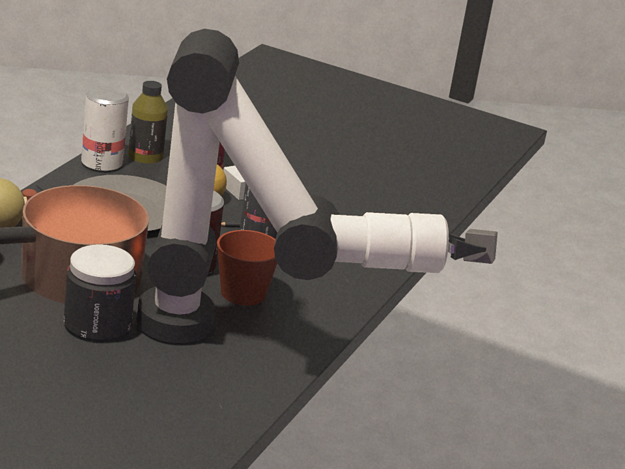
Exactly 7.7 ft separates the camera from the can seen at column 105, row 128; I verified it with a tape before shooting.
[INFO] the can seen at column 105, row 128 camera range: 7.7 ft
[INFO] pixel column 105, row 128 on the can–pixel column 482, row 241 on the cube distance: 2.3 ft
